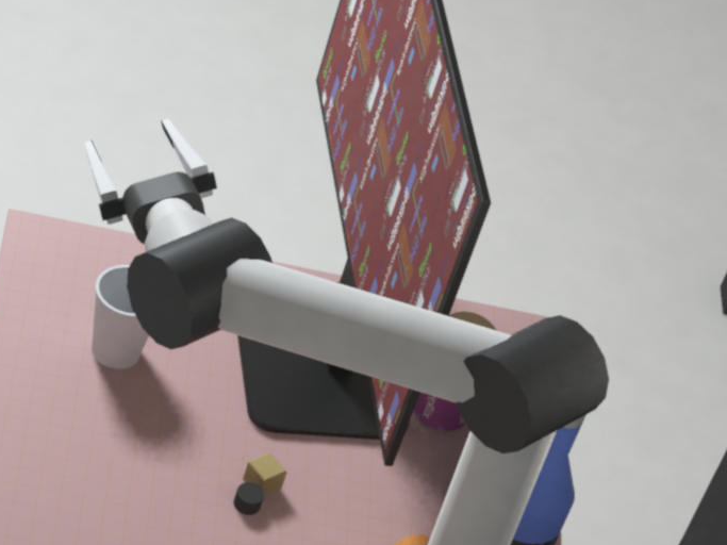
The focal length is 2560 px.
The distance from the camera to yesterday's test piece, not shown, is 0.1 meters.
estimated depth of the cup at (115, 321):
2.6 meters
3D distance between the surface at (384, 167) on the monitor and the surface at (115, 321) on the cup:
0.3 meters
